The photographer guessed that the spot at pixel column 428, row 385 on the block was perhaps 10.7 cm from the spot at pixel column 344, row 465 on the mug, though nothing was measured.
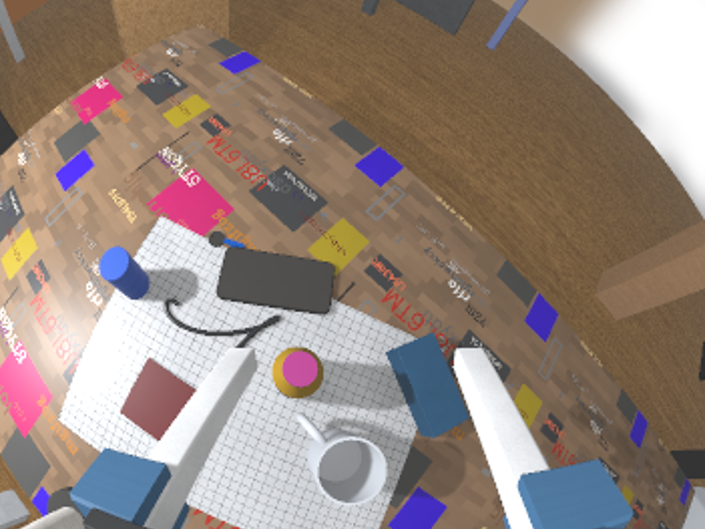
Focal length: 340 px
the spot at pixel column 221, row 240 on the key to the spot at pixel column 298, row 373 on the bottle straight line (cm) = 23.2
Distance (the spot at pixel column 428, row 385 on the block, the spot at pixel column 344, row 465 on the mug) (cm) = 13.9
